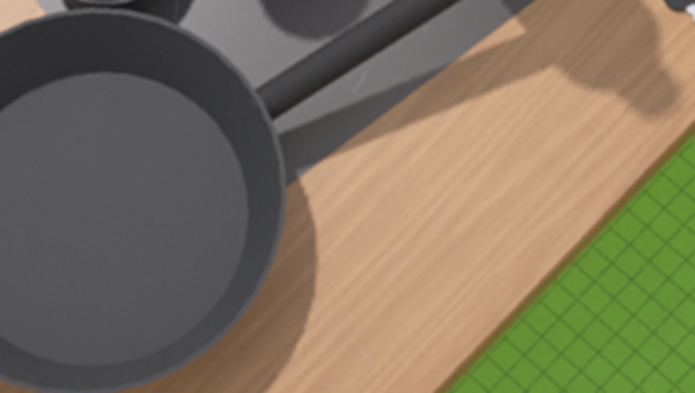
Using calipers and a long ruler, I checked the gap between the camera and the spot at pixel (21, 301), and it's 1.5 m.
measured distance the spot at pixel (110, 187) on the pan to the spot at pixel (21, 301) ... 0.09 m.
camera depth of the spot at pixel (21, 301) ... 1.5 m.
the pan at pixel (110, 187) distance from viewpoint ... 1.52 m.
